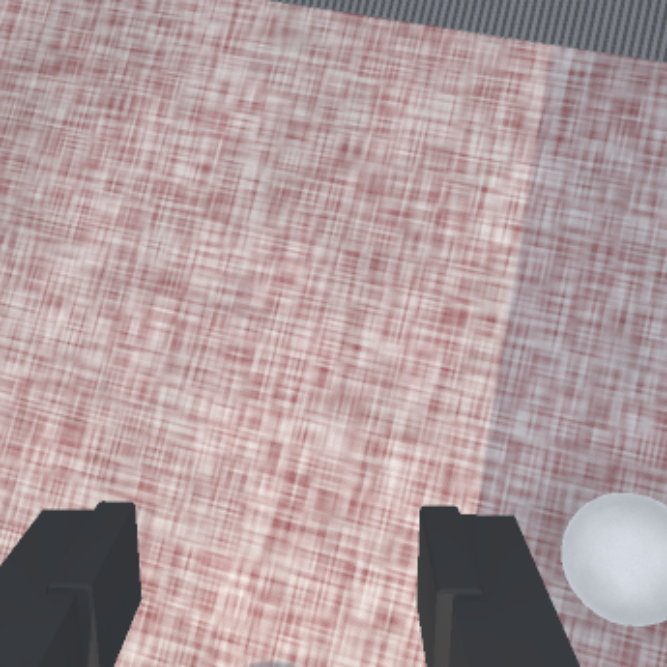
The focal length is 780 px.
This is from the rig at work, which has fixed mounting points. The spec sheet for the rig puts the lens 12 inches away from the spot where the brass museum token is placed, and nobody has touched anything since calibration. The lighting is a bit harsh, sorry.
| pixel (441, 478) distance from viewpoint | 18 inches |
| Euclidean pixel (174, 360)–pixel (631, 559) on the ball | 11 inches |
